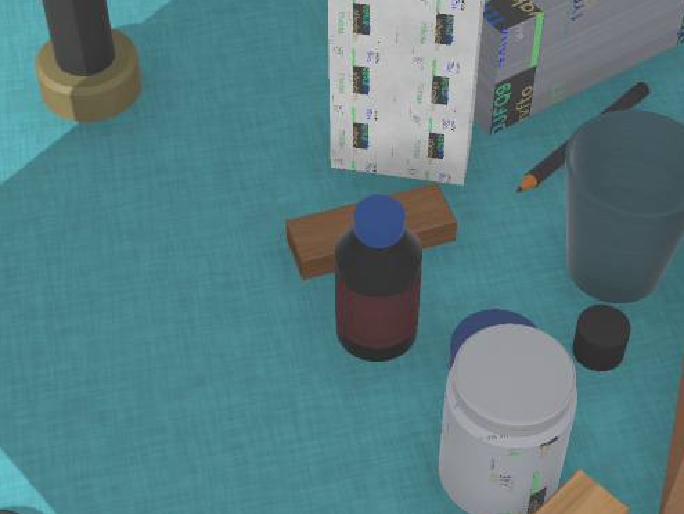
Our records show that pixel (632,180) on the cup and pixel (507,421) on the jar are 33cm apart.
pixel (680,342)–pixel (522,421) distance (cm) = 27
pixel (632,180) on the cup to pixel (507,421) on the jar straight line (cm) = 33
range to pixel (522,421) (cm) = 93
